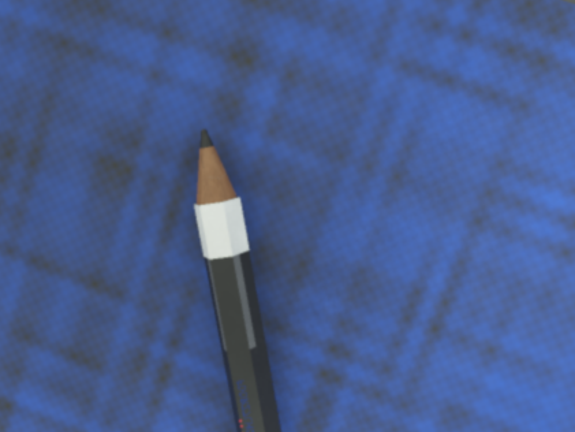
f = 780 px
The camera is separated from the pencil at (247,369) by 14.9 cm.
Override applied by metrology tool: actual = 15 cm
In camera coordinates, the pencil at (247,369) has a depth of 15 cm.
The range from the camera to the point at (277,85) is 14.8 cm.
